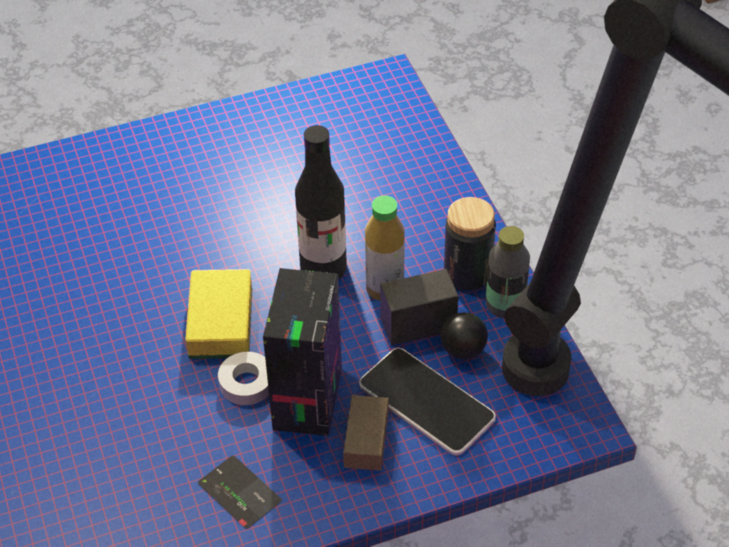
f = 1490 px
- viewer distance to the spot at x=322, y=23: 3.45 metres
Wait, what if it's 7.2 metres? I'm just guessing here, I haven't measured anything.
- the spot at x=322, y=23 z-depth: 3.45 metres
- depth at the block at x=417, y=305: 1.77 metres
